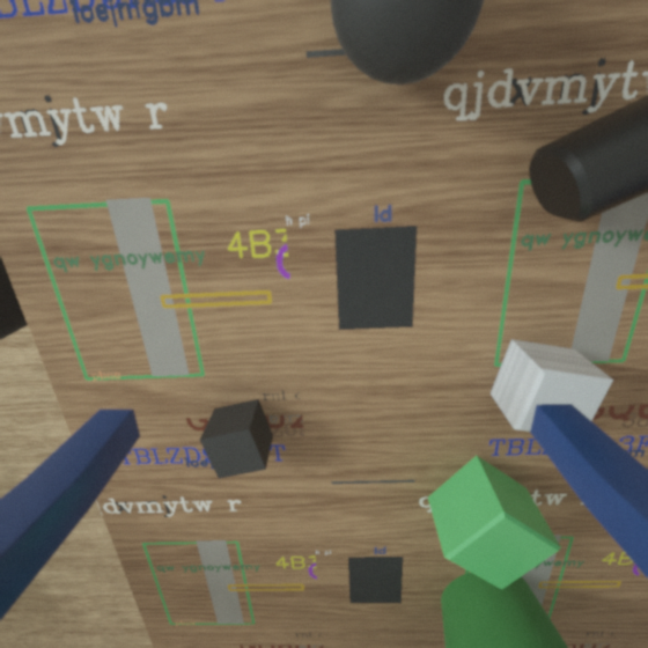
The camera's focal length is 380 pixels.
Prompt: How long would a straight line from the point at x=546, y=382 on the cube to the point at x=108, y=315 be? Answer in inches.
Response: 7.4 inches

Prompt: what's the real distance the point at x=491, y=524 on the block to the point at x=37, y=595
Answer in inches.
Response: 76.9 inches

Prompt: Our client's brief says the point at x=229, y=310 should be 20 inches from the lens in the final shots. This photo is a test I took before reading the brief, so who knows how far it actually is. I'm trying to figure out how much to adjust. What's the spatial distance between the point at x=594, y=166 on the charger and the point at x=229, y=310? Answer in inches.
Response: 5.5 inches

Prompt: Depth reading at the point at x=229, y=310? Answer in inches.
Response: 6.7 inches

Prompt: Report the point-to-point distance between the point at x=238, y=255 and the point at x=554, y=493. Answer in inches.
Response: 8.2 inches

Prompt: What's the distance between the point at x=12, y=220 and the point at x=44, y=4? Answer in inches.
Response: 3.1 inches

